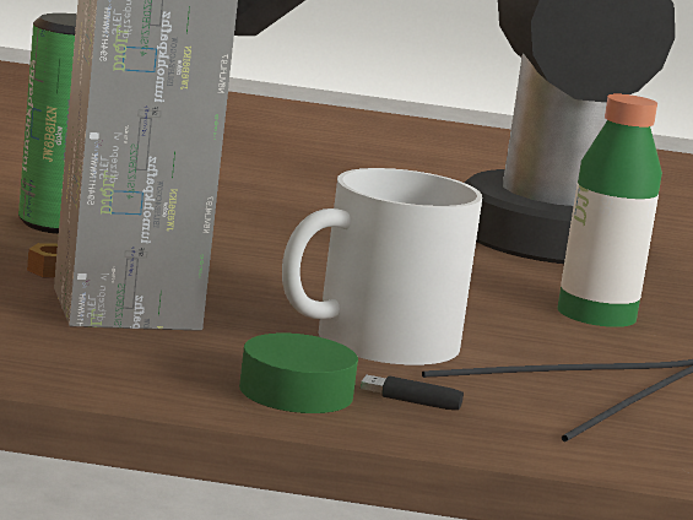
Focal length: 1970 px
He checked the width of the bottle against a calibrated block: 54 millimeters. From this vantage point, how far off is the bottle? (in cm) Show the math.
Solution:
Actual size ≈ 5.4 cm (given)
Endpoints: (574, 203), (653, 216)
Size in pixels = √((653 − 574)² + (216 − 203)²) = 80 px
Depth = focal length × actual size ÷ size in pixels = 1970 × 5.4 ÷ 80 = 133.0 cm
